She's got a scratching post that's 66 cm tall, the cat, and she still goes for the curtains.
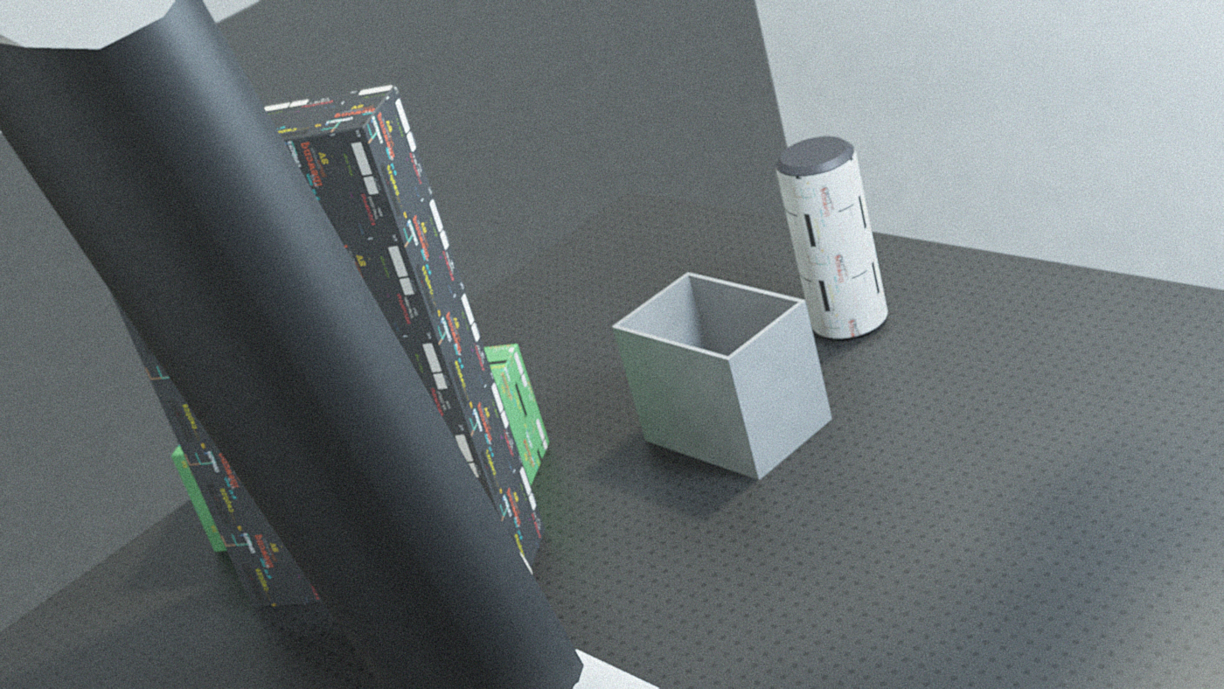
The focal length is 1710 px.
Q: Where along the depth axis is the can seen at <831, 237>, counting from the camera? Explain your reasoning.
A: True span ~ 5.2 cm
Endpoints: (794, 246), (870, 231)
Span in pixels = sqrt((870 - 794)**2 + (246 - 231)**2) = 77 px
Distance = focal length * true span / span in pixels = 1710 * 5.2 / 77 = 115.5 cm
